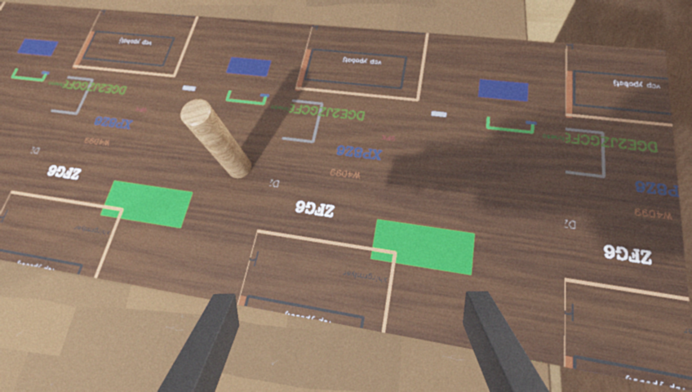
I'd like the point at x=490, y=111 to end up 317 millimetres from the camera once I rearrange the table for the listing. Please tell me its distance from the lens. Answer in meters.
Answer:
approximately 0.309 m
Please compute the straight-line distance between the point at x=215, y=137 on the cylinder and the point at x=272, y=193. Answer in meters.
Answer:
approximately 0.064 m
